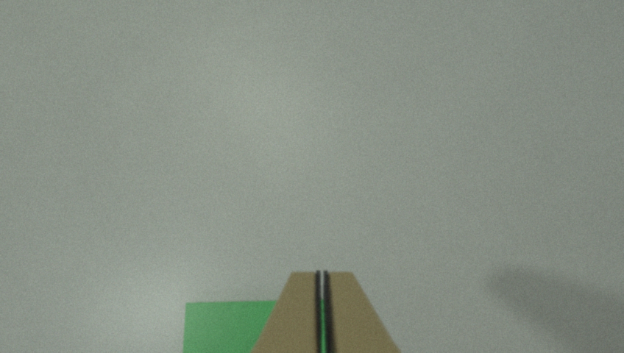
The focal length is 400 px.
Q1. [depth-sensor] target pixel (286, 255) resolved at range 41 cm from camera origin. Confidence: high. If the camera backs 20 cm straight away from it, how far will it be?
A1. That comes to 61 cm.

